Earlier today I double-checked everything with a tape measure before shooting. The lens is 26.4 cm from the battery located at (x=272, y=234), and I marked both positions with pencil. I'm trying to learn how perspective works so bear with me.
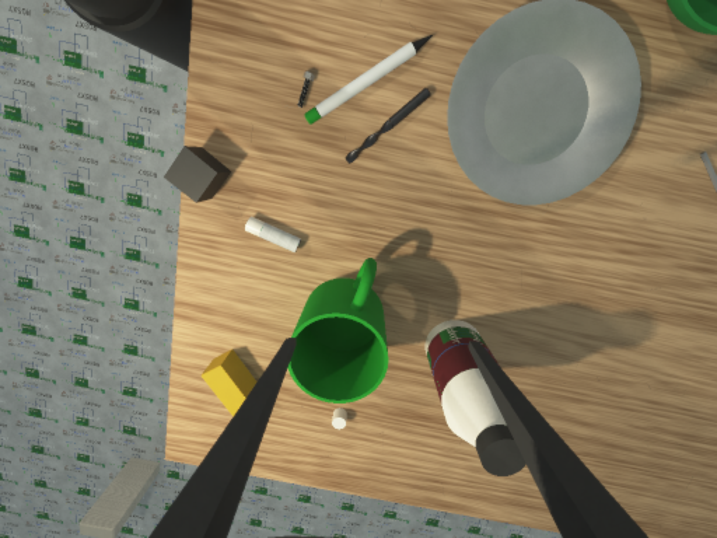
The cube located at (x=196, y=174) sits 23.8 cm from the camera.
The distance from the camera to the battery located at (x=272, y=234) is 26.4 cm.
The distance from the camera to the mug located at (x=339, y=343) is 29.9 cm.
